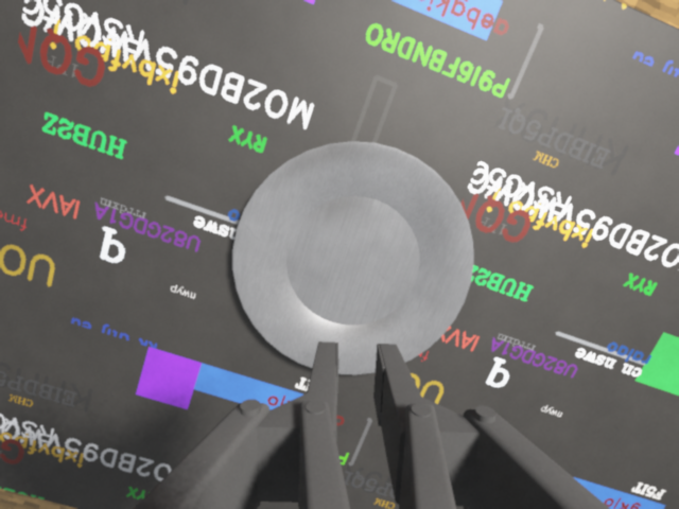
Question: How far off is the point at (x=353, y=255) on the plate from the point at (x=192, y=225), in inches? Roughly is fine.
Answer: 6 inches

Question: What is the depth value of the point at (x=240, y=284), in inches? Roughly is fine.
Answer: 14 inches

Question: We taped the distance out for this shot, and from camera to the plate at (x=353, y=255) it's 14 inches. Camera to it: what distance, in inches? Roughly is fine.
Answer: 14 inches

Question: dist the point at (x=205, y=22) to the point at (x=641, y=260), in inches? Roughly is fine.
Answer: 17 inches

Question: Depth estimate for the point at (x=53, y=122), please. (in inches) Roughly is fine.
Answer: 13 inches

